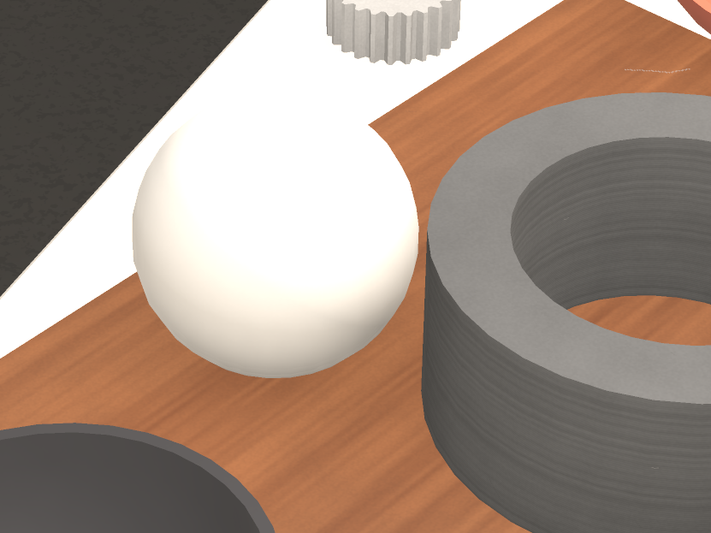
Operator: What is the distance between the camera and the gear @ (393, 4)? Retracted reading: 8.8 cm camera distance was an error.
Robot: 69.5 cm
